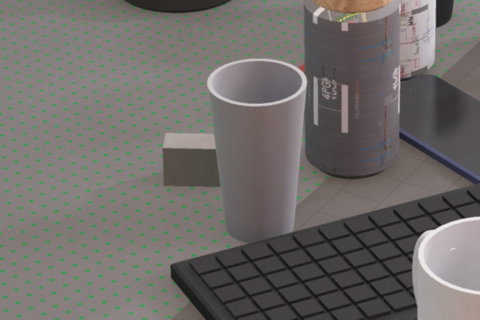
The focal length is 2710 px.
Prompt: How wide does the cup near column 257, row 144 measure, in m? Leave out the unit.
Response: 0.06

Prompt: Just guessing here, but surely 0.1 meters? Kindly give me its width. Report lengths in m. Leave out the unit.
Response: 0.06

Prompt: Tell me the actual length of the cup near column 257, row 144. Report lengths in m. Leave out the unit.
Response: 0.12

